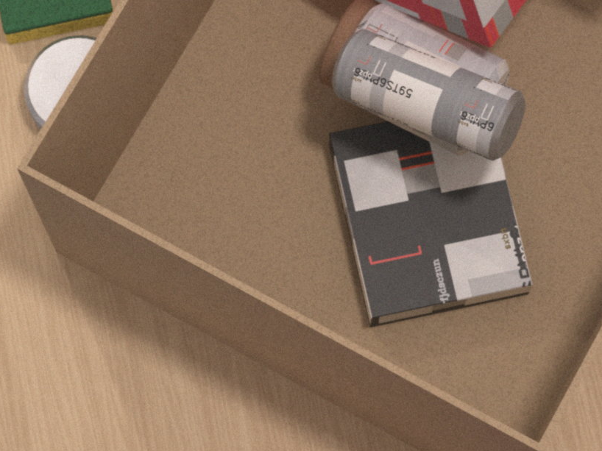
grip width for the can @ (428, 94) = 0.05 m
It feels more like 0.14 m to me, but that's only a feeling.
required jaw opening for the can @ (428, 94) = 0.05 m
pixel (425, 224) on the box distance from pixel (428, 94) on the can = 0.14 m
